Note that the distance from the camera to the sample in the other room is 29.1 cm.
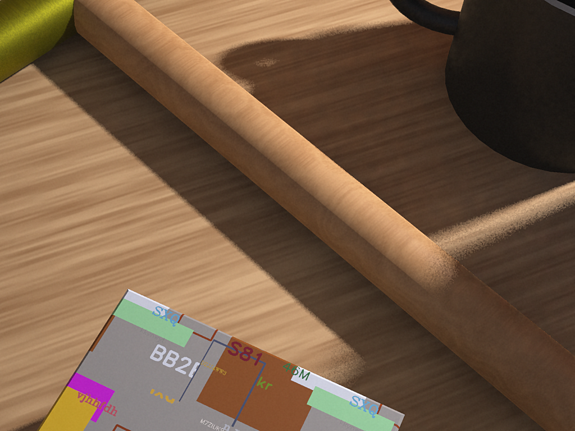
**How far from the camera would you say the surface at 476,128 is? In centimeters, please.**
38.3 cm

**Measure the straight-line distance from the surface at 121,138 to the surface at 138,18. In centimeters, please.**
4.8 cm

